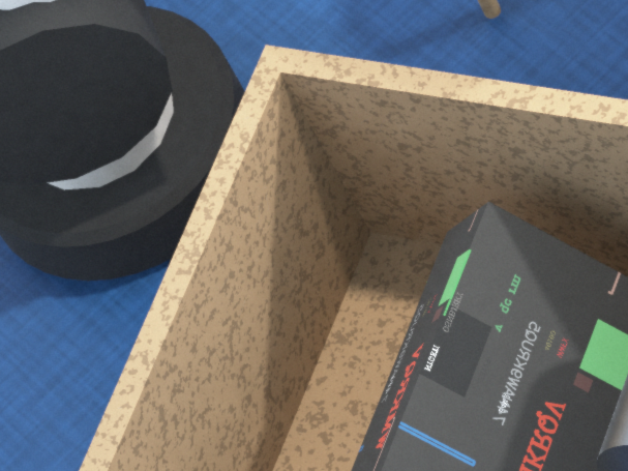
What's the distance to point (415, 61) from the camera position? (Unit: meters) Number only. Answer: 1.54
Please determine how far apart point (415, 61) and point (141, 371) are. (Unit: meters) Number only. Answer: 0.25
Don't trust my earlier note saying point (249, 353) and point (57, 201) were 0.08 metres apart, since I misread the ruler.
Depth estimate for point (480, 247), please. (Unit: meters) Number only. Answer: 1.36
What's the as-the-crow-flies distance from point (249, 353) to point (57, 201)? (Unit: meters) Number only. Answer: 0.14
